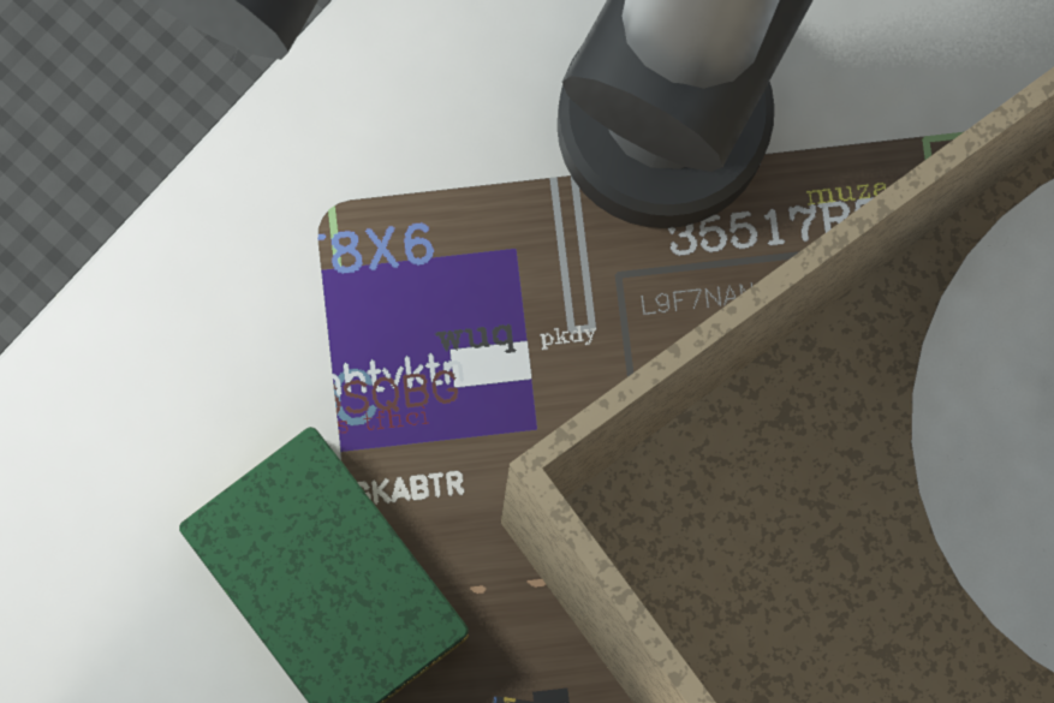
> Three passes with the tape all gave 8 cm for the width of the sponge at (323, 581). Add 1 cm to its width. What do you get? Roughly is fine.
9 cm
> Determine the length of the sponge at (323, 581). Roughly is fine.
Approximately 12 cm
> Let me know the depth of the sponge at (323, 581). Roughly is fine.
Approximately 128 cm
